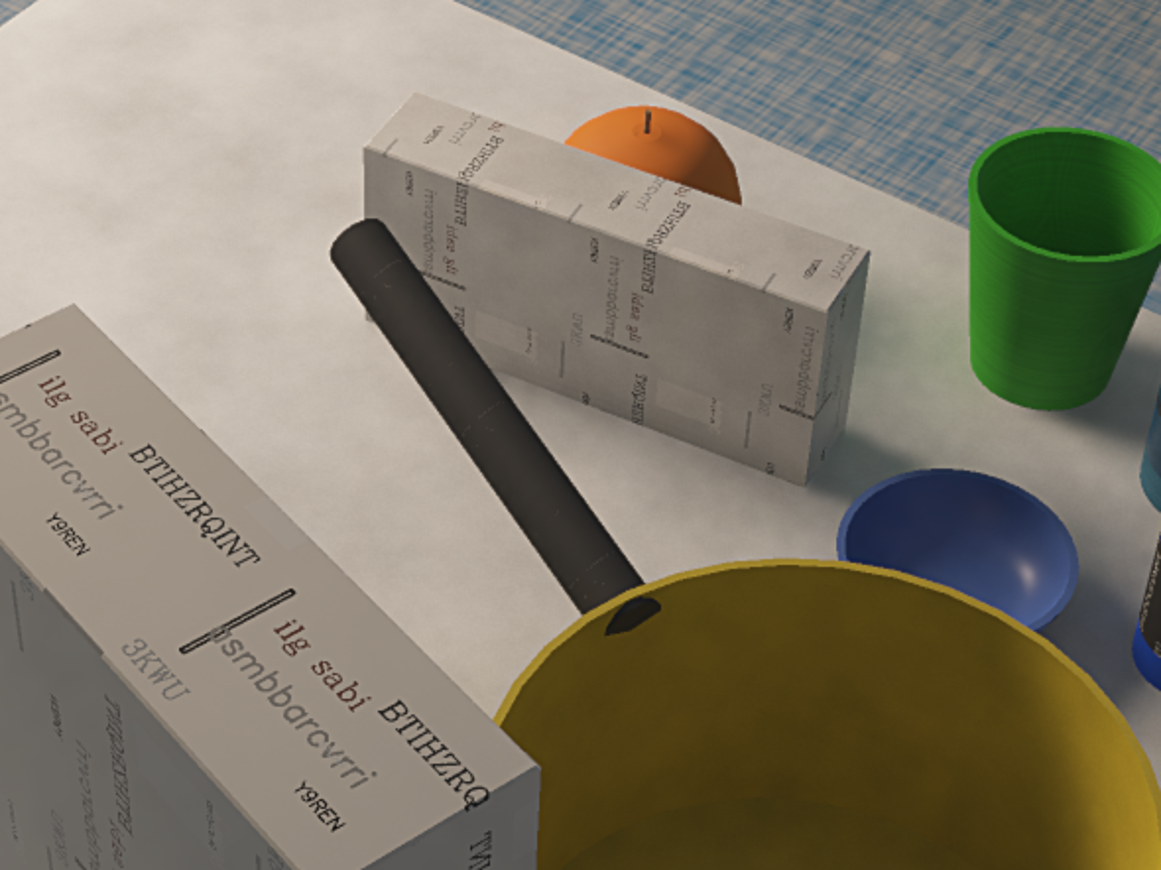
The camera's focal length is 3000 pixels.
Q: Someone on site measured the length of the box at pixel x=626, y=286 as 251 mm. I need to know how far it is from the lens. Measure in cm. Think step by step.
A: True span ≈ 25.1 cm (given)
Endpoints: (365, 204), (852, 374)
Span in the image = √((852 − 365)² + (374 − 204)²) = 516 px
Distance from the camera = focal length × true span / span in the image = 3000 × 25.1 / 516 = 145.9 cm
